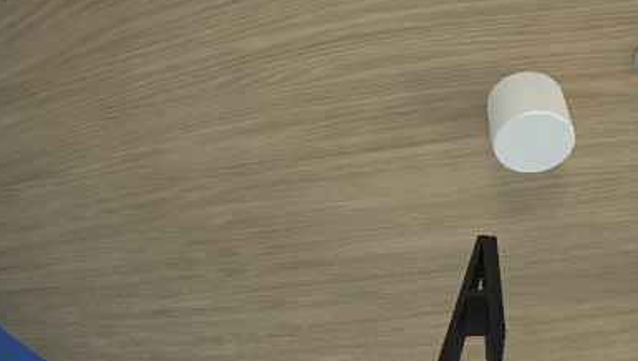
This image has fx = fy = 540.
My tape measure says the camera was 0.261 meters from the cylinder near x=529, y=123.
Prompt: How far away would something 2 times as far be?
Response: 0.522 meters.

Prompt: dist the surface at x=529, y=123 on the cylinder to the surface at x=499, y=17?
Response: 0.059 meters.

